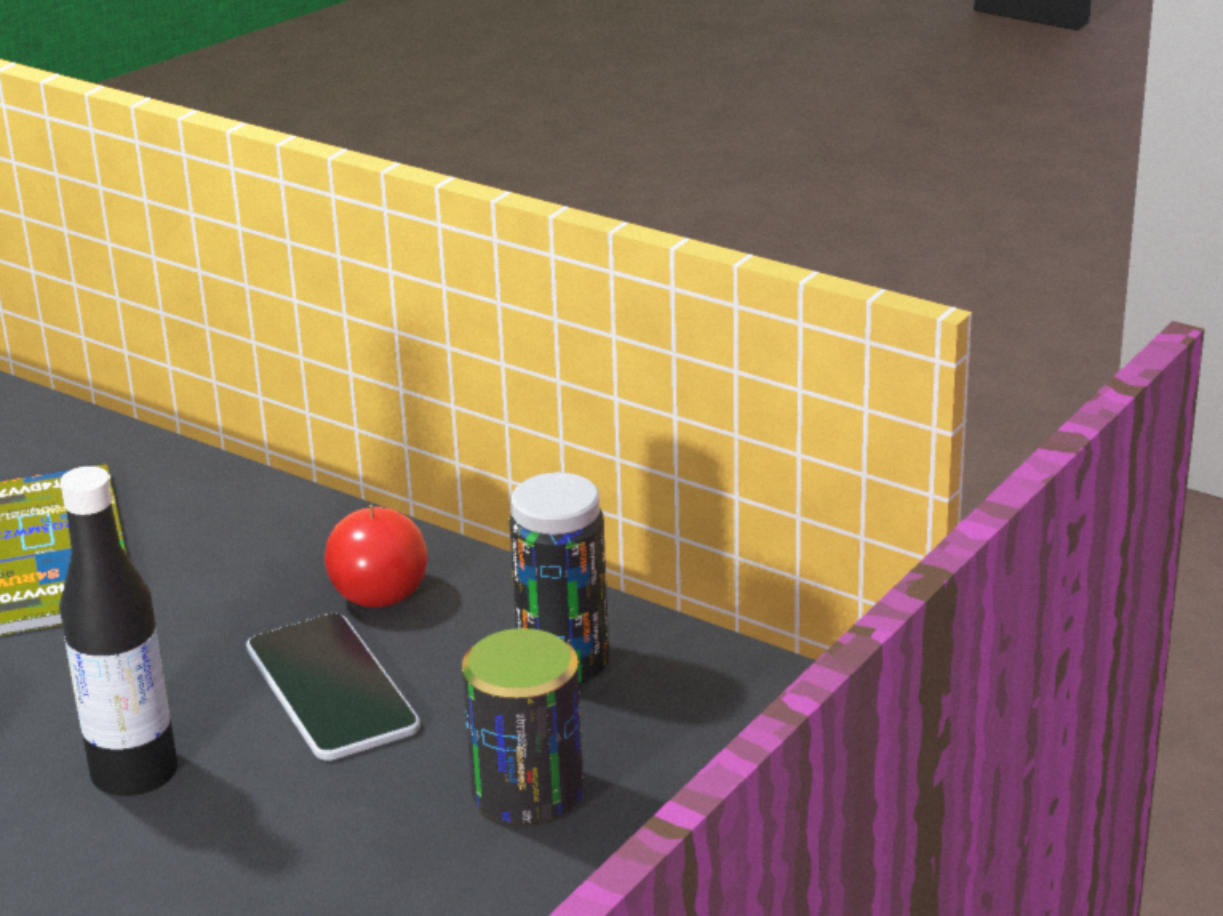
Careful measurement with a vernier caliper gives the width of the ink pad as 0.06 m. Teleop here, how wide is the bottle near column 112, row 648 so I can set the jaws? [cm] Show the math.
Depth ≈ 163.0 cm
Edges: (64, 639), (154, 623)
Apparent size = √((154 - 64)² + (639 - 623)²) = 91 px
Focal length ≈ 2510 px
Actual size = depth · apparent size / focal length = 163.0 · 91 / 2510 = 5.9 cm
